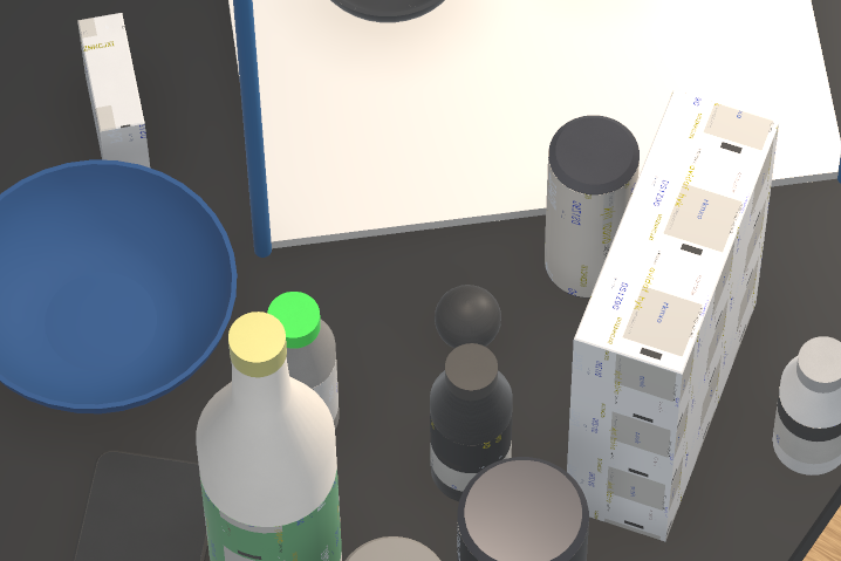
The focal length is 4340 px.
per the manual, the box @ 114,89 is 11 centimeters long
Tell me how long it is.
11 centimeters
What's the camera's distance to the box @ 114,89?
319 centimeters
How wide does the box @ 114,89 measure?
3 centimeters
